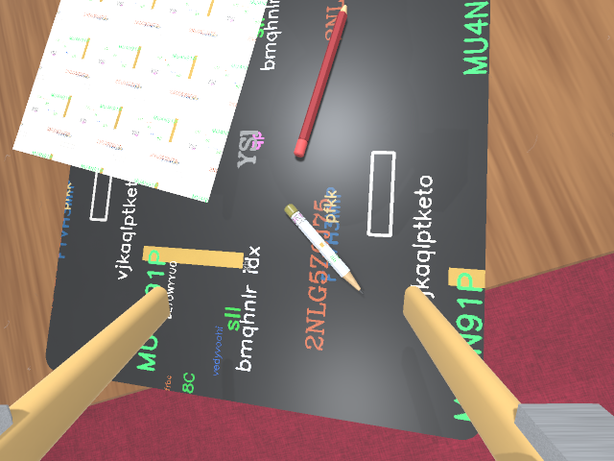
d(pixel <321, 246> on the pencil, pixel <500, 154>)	14cm
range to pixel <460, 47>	20cm
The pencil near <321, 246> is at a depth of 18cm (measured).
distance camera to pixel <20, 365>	22cm
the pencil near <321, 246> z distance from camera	18cm
